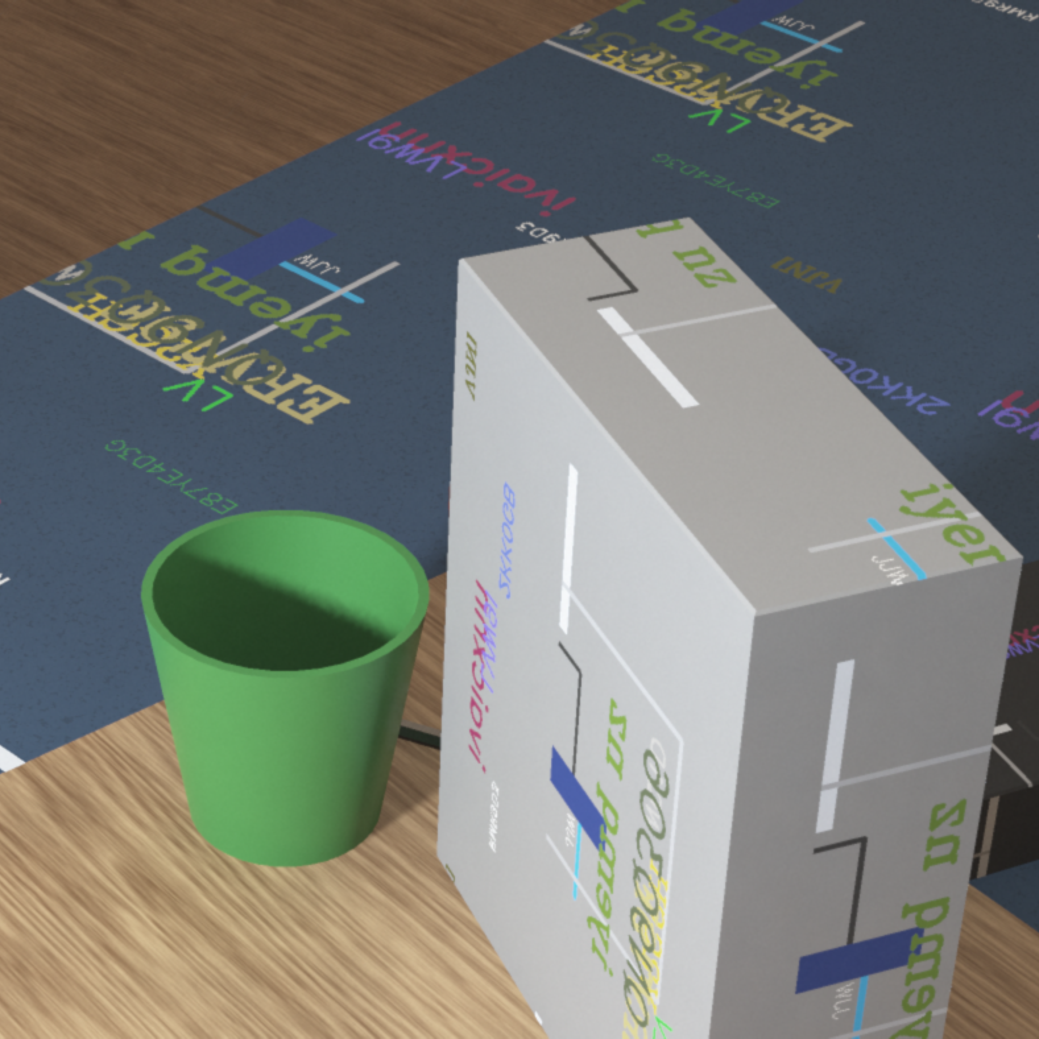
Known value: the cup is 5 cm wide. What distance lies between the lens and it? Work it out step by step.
Real span ~ 5.0 cm (your figure)
Endpoints: (167, 714), (415, 657)
Span in pixels = sqrt((415 - 167)**2 + (714 - 657)**2) = 254 px
Focal length ~ 3020 px
Depth = focal length * real span / span in pixels = 3020 * 5.0 / 254 = 59.4 cm
